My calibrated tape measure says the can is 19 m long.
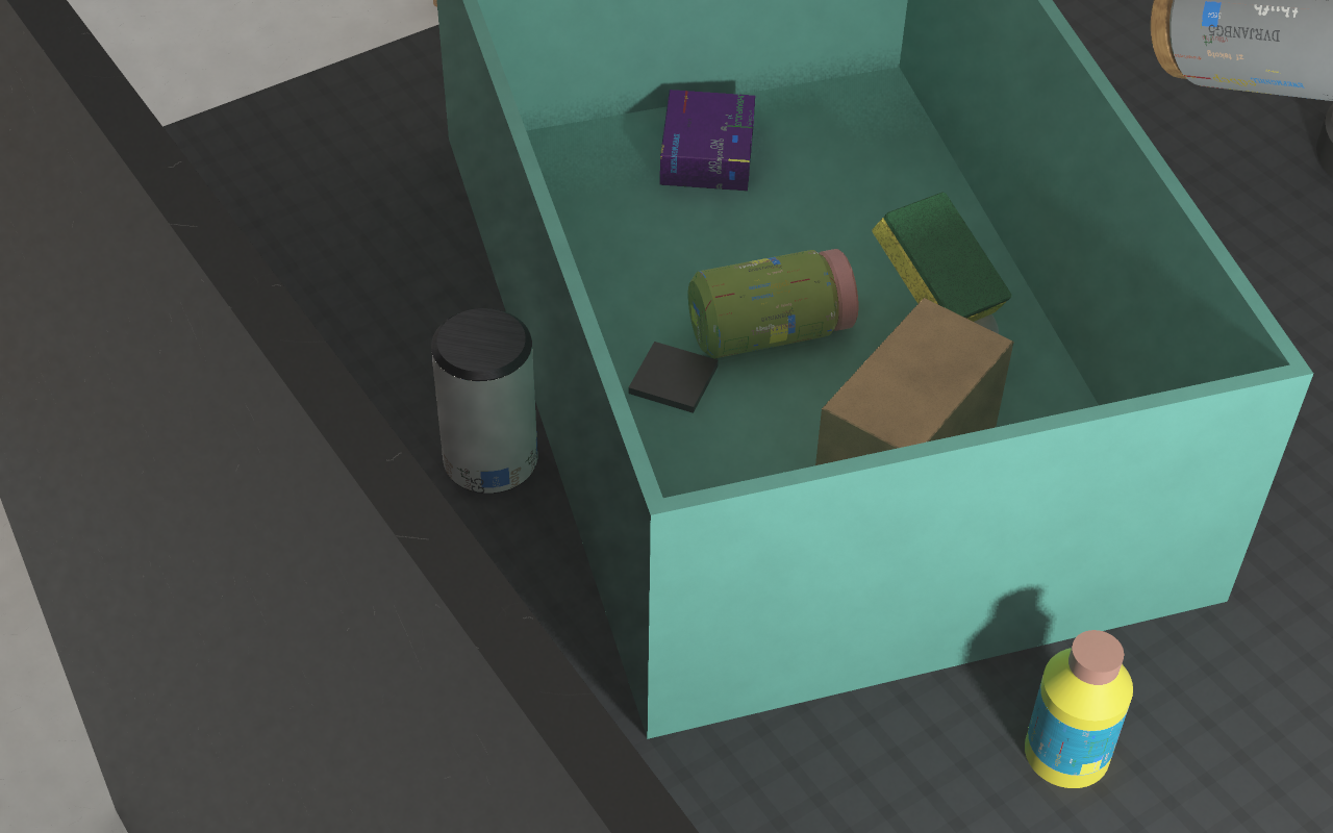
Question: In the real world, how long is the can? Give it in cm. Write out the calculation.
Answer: 19 m can't be right, so I'll go by the picture.
Depth ≈ 131.7 cm
Opposite edges: (479, 308), (491, 493)
Apparent size = √((491 − 479)² + (493 − 308)²) = 185 px
Focal length ≈ 1960 px
Physical size = depth × apparent size / focal length = 131.7 × 185 / 1960 = 12.4 cm
